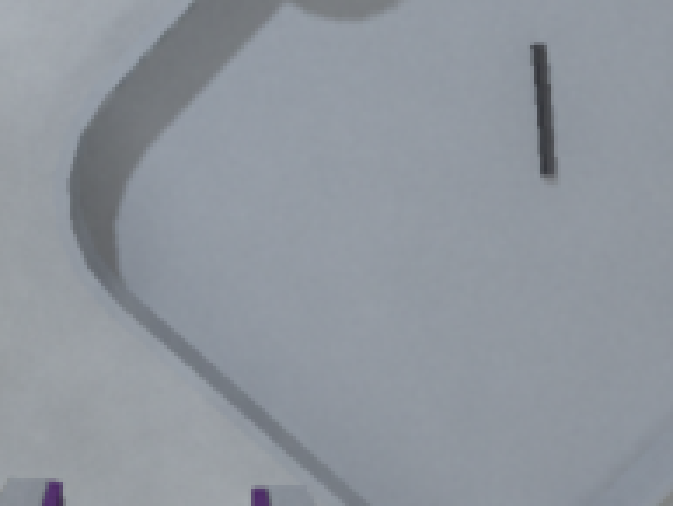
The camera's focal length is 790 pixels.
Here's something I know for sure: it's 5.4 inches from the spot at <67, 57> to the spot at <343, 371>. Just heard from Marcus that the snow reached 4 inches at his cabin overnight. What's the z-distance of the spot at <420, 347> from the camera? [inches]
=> Depth: 10.6 inches.
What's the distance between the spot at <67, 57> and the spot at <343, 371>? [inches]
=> I get 5.4 inches.
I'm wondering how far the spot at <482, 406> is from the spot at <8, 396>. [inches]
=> Straight line: 6.6 inches.
